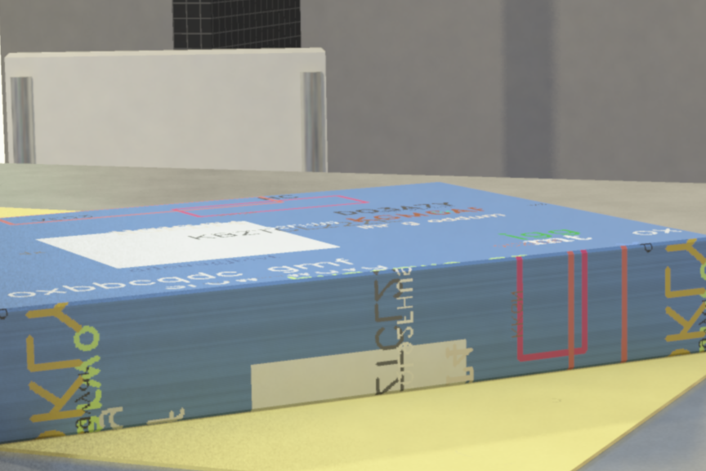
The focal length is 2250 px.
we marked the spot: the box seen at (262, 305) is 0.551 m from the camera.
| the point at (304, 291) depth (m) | 0.556 |
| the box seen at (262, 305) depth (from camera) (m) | 0.551 |
